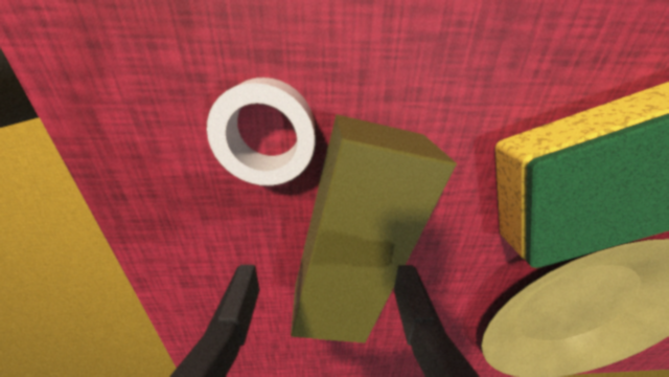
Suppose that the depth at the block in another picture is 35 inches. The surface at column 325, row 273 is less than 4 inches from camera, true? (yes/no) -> no
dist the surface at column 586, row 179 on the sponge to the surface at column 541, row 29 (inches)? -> approx. 2.9 inches
